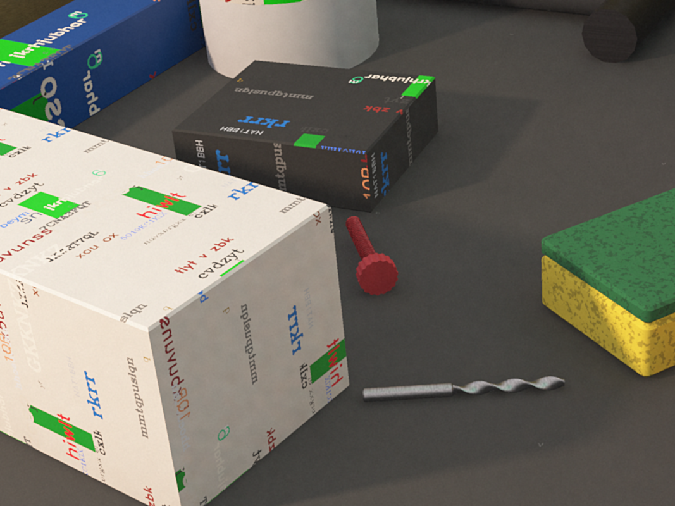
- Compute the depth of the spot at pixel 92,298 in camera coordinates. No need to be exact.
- 38 cm
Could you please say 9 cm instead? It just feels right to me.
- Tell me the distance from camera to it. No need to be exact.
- 38 cm
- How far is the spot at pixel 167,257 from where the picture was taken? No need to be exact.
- 40 cm
